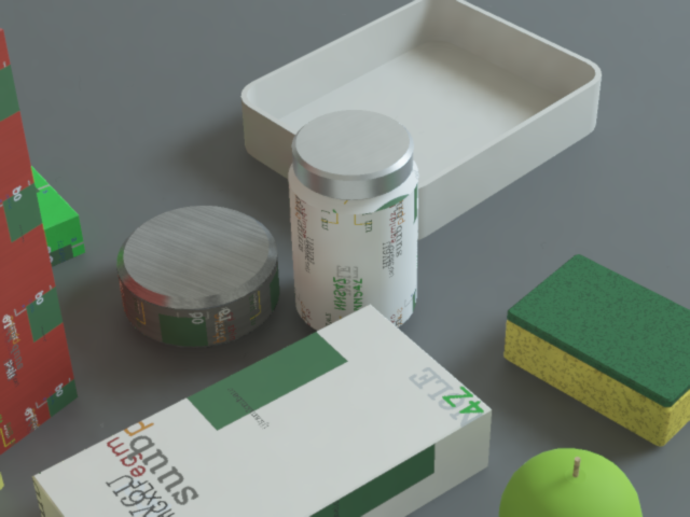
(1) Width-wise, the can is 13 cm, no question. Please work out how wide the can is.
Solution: 13 cm.
